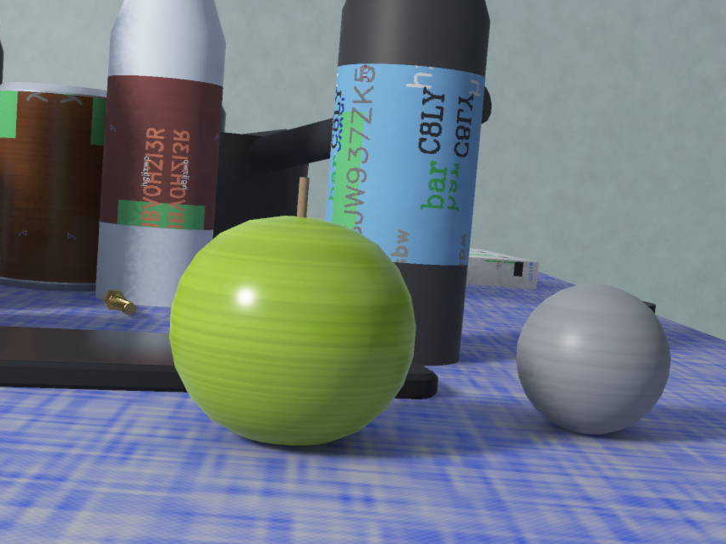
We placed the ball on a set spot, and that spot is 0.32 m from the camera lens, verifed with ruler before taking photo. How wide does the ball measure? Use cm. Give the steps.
Depth ≈ 32.0 cm (from the question)
Endpoints: (524, 324), (661, 393)
Span in pixels = √((661 − 524)² + (393 − 324)²) = 153 px
Focal length ≈ 1100 px
Real span = depth × span in pixels / focal length = 32.0 × 153 / 1100 = 4.5 cm
